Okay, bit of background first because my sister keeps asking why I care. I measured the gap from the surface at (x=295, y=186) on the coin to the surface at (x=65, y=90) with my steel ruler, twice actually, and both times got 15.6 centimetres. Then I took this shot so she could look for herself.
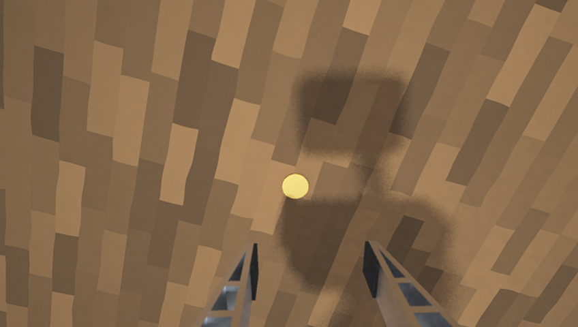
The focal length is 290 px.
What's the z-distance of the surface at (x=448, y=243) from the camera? 21.9 centimetres
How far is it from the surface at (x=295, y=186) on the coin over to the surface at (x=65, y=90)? 15.6 centimetres
